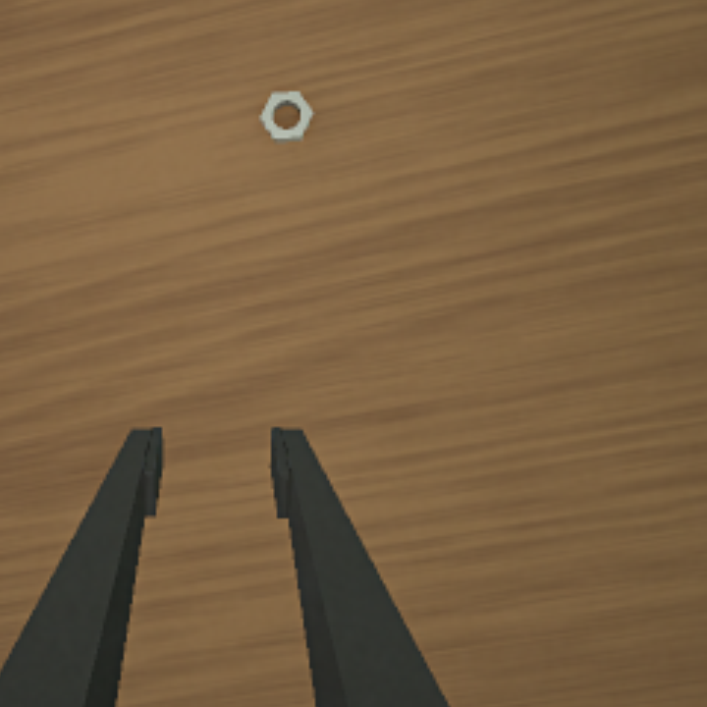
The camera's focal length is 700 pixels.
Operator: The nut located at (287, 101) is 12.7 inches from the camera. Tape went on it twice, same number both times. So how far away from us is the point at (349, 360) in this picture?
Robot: 13.9 inches.
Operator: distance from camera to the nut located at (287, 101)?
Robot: 12.7 inches.
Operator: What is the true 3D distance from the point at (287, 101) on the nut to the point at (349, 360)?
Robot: 5.1 inches.
